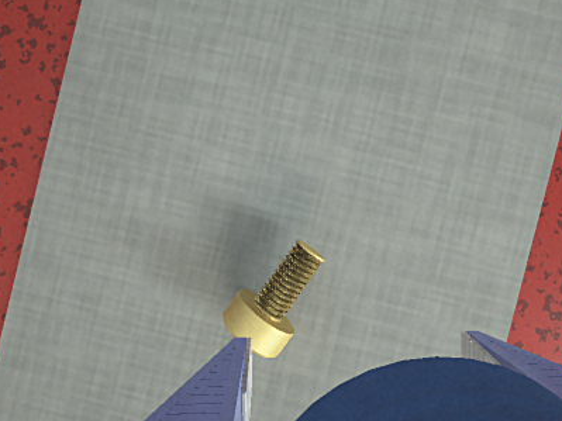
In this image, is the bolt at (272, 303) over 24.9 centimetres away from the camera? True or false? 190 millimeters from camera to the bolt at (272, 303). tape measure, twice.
false
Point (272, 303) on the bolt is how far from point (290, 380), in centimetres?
4.8 centimetres
